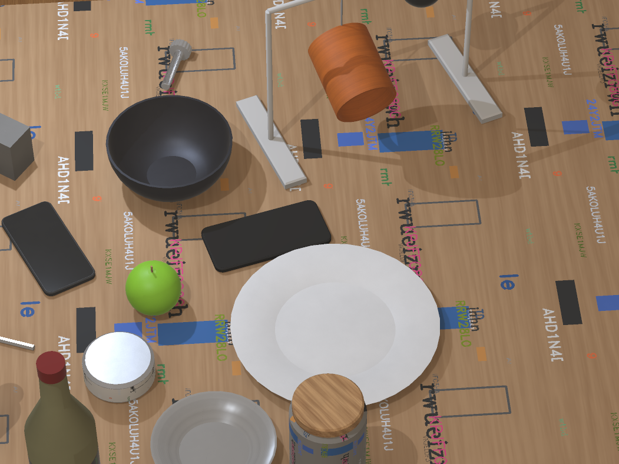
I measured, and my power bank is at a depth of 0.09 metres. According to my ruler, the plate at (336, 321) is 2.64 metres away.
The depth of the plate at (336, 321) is 2.64 metres.
